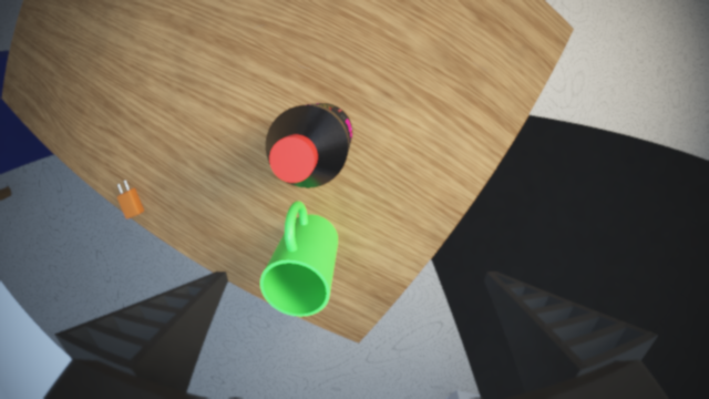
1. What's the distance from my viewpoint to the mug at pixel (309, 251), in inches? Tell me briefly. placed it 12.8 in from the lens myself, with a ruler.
It's 12.8 in.
